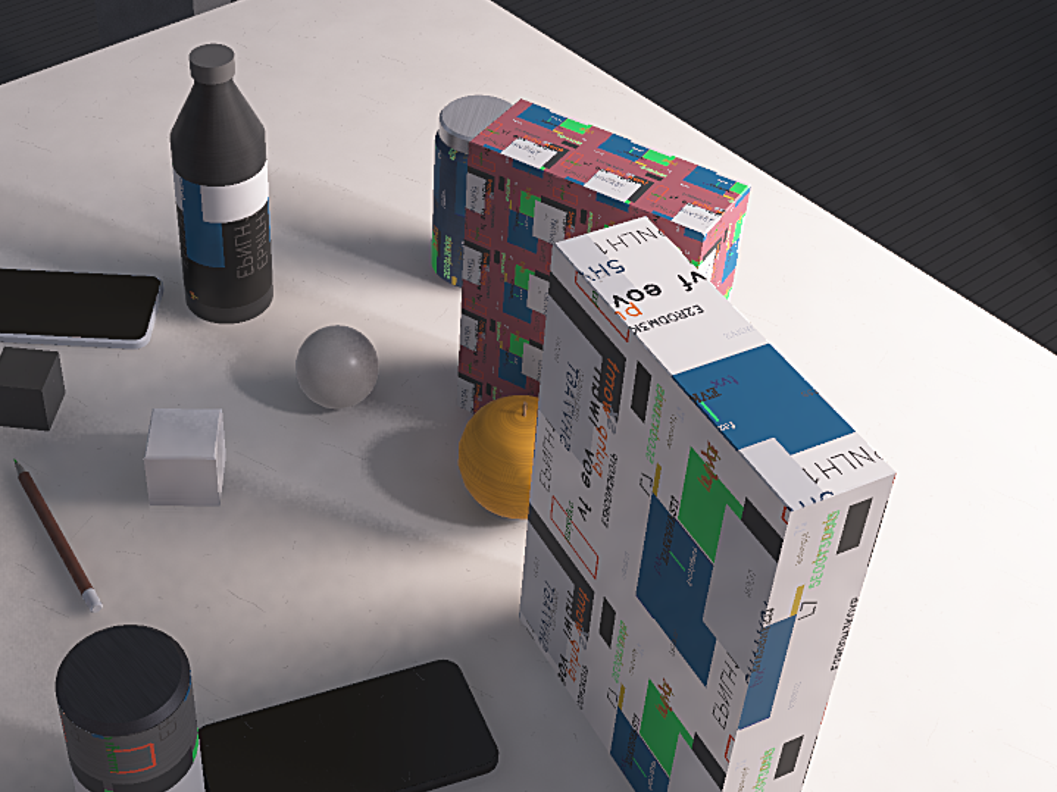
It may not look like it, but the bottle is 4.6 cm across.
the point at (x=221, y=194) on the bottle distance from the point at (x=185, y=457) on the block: 14.2 cm
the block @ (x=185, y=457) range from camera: 74.2 cm
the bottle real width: 4.6 cm
